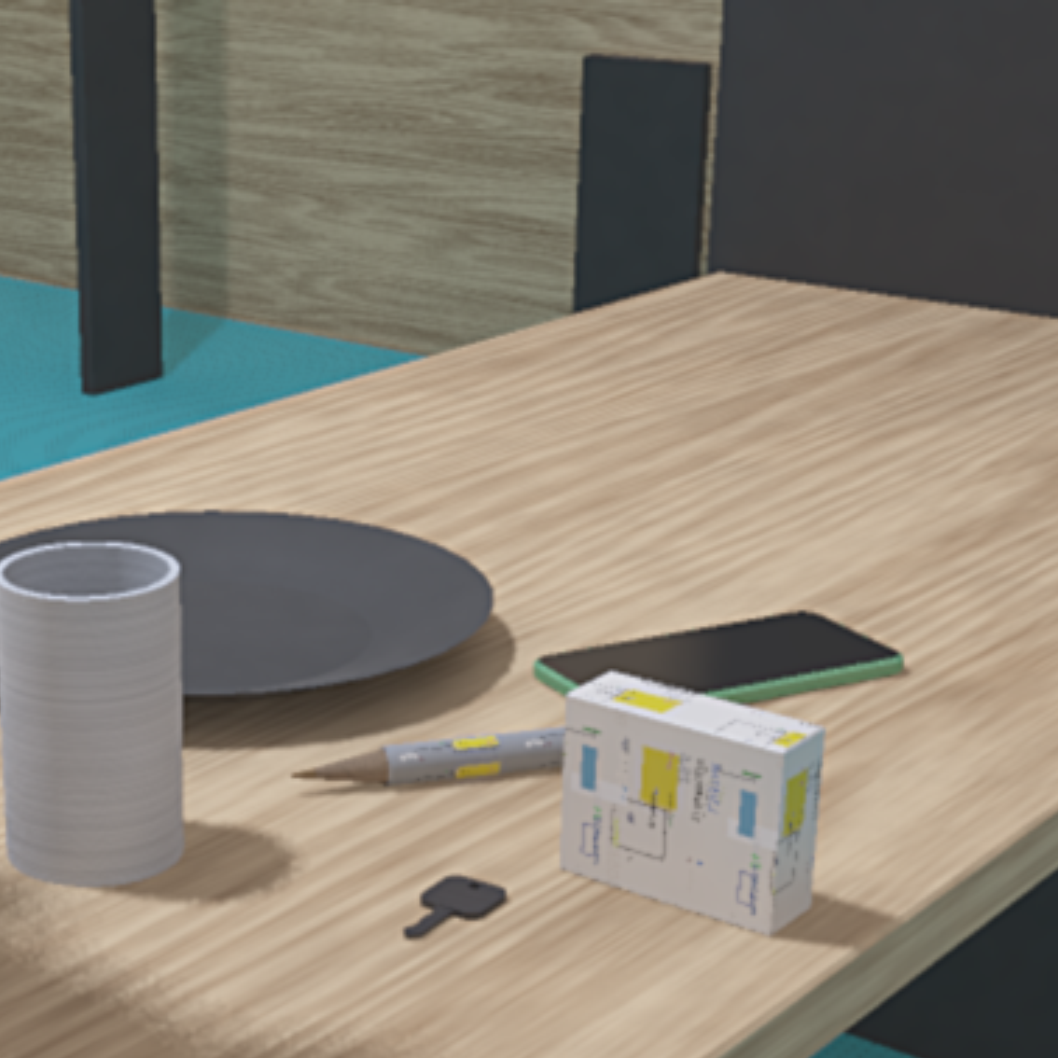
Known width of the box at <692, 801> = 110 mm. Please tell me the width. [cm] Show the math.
Real size ≈ 11.0 cm (your figure)
So the width is 11.0 cm.
